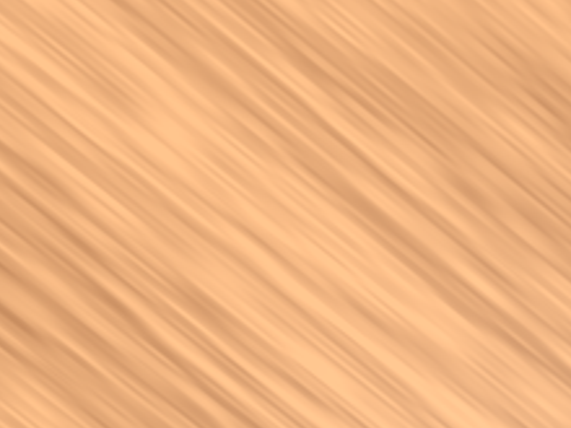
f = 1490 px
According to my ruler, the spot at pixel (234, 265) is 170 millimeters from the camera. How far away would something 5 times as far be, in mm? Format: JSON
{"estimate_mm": 850}
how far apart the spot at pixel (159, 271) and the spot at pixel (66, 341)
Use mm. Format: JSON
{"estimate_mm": 13}
